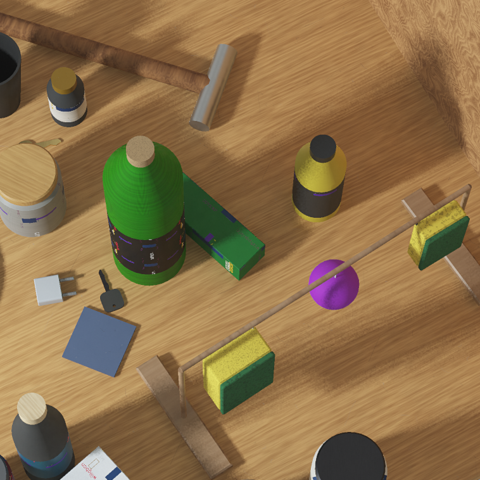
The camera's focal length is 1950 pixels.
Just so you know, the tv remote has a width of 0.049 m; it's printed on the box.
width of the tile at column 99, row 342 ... 0.07 m
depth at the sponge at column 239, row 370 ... 2.12 m
